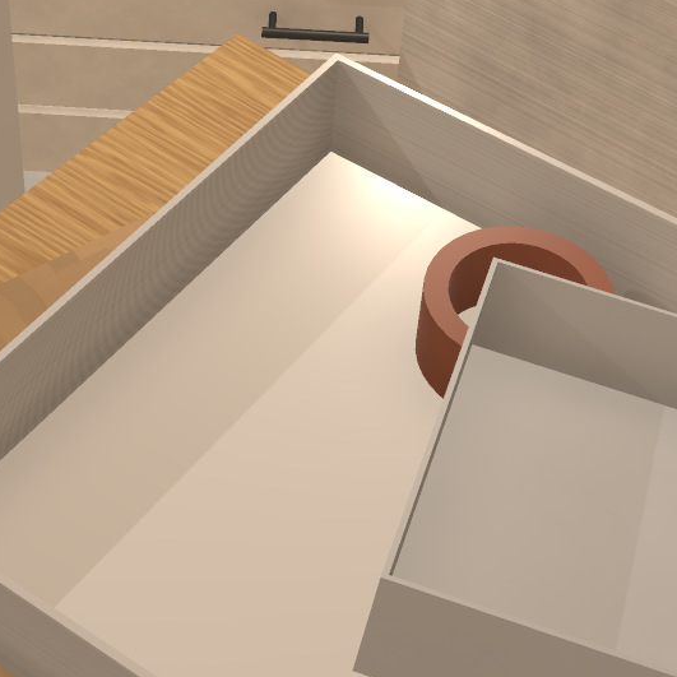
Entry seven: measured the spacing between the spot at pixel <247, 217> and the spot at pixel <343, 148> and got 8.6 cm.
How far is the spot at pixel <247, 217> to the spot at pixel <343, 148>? 8.6 cm
